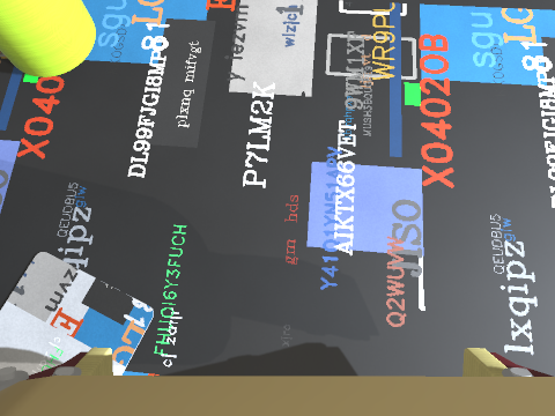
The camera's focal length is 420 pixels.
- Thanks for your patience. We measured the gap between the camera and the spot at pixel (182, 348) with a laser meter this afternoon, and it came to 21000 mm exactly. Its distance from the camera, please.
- It looks closer to 155 mm, so I'd double-check that 21000 mm.
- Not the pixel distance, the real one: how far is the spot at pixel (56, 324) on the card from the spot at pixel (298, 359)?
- I'd say 92 mm.
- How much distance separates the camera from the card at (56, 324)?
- That's 156 mm.
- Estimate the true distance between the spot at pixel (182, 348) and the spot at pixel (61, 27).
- They're about 138 mm apart.
